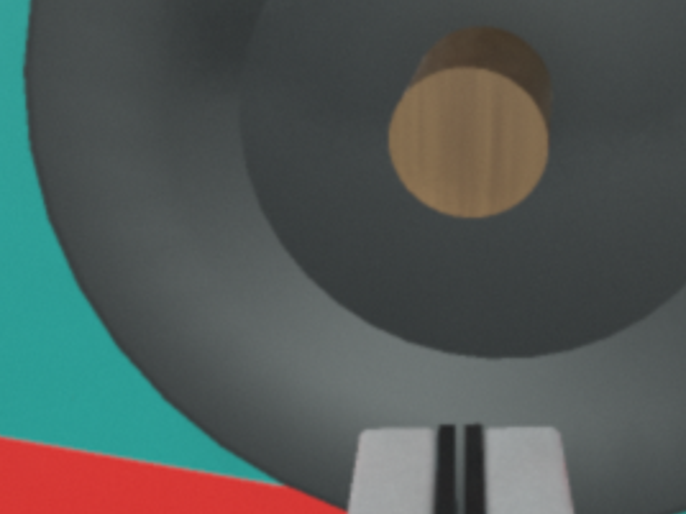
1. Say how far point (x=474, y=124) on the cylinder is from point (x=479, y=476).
Roughly 0.152 m
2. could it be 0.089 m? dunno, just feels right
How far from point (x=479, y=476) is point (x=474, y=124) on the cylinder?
Roughly 0.152 m
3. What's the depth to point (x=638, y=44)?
Roughly 0.262 m
